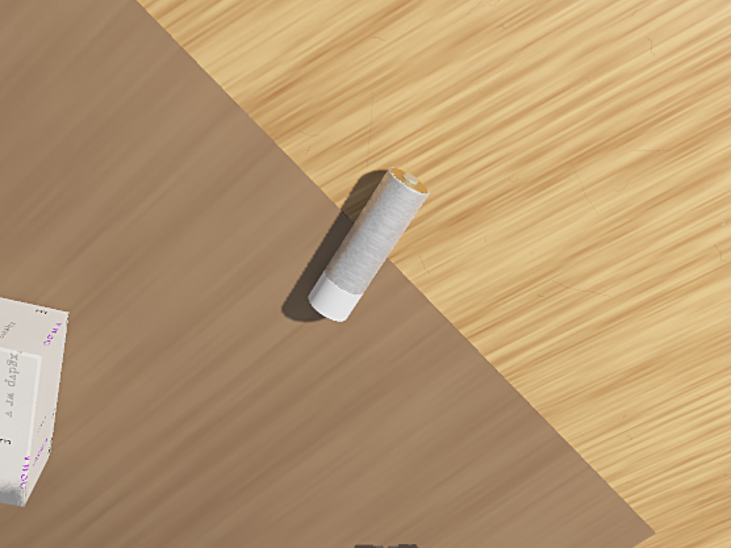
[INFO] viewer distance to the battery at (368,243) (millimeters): 245
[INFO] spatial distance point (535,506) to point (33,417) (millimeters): 184
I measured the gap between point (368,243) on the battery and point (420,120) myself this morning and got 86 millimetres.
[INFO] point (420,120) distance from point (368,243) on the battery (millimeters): 86
